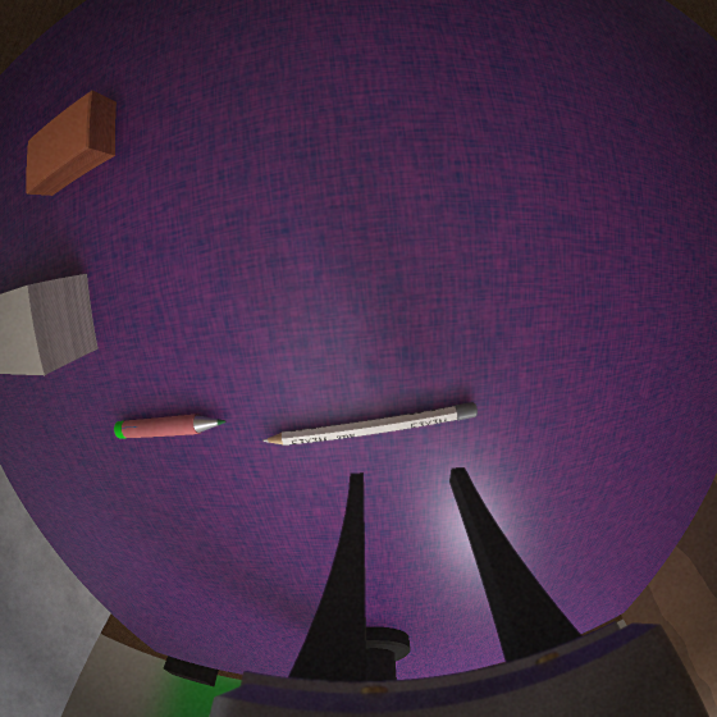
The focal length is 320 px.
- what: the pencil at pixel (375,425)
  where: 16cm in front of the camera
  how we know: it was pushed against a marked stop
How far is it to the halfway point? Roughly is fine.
8cm
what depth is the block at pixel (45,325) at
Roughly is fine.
about 11cm
